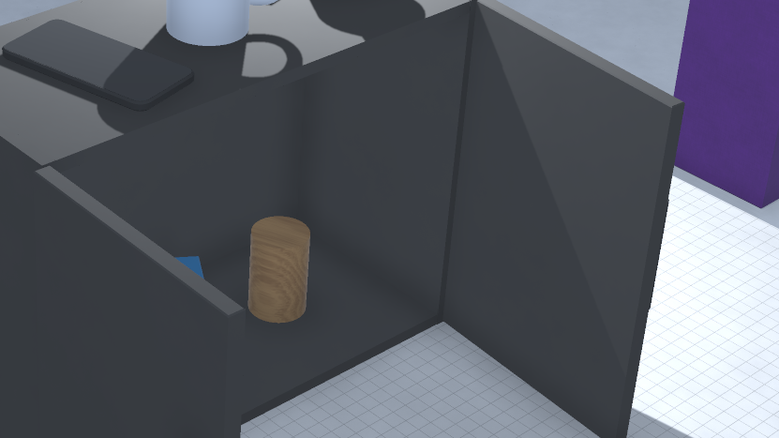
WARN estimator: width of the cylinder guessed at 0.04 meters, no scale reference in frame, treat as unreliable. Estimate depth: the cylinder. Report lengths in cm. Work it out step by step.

True span: about 5.1 cm
Endpoints: (250, 267), (308, 271)
Apparent span = sqrt((308 - 250)^2 + (271 - 267)^2) = 58 px
Focal length: about 1860 px
Distance = focal length * true span / apparent span = 1860 * 5.1 / 58 = 163.6 cm
